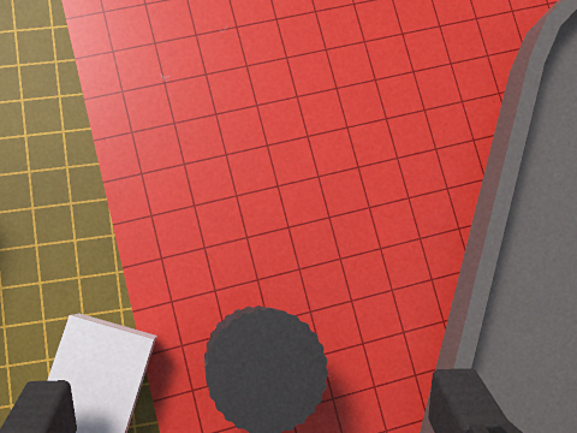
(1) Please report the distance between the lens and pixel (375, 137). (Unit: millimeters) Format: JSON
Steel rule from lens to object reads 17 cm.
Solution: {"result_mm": 170}
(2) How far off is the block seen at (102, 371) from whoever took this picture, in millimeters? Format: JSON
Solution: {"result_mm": 138}
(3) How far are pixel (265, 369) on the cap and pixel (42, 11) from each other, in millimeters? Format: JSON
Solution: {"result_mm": 117}
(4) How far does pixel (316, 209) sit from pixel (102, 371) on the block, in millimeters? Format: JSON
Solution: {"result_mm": 71}
